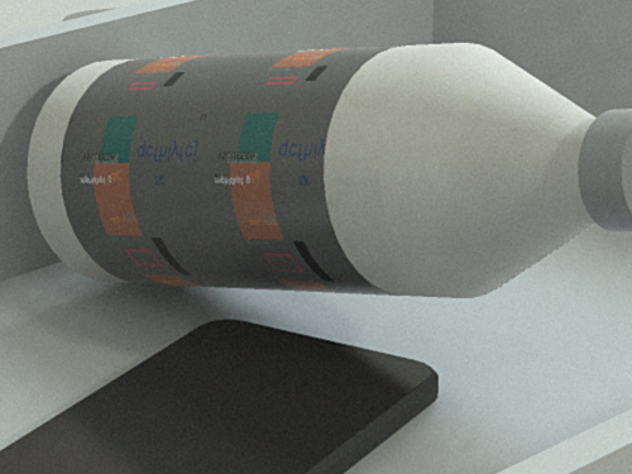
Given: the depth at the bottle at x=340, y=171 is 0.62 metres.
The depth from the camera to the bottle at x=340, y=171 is 0.62 metres.
